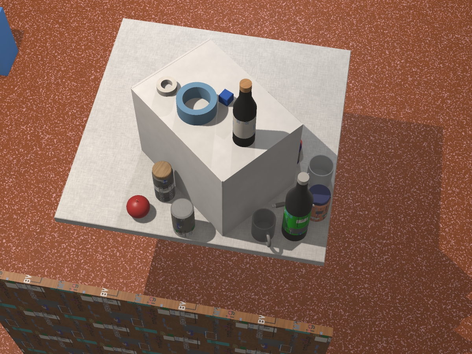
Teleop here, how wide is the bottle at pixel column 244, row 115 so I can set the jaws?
I'd estimate 0.06 metres.
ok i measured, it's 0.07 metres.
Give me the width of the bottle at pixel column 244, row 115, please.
According to the information above, 0.07 metres.
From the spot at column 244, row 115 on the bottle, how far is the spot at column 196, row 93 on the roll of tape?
Straight line: 0.29 metres.
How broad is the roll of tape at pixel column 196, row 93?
0.13 metres
